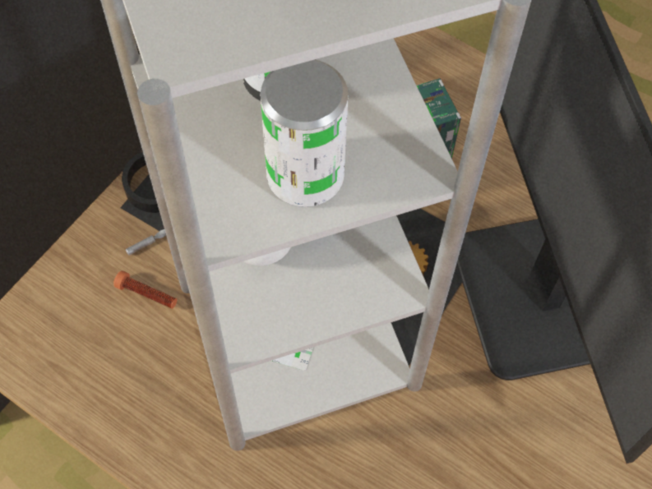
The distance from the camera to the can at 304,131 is 73 cm.
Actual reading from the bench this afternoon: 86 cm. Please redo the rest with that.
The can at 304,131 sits 86 cm from the camera.
